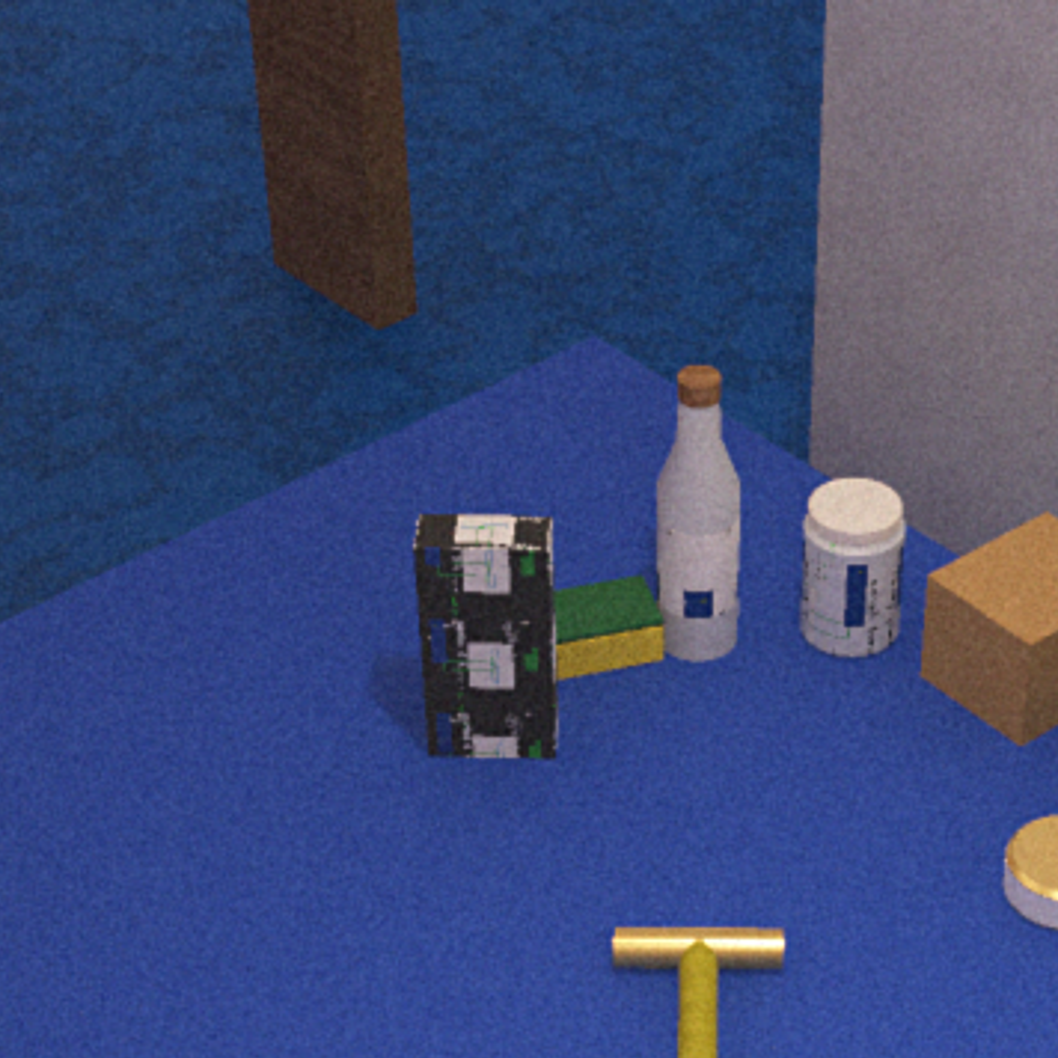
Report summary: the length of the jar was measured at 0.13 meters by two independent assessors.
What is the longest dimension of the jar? 0.13 meters.
